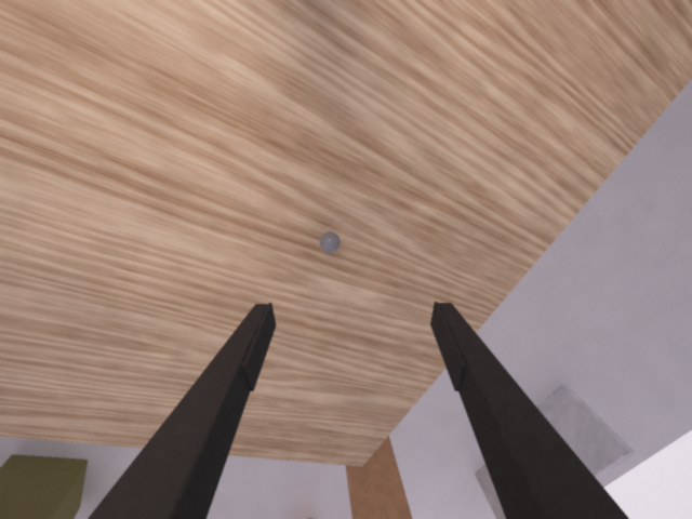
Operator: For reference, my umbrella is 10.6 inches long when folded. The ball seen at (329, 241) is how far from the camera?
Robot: About 12.6 inches
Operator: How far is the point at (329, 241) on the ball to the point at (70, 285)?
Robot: About 12.6 inches
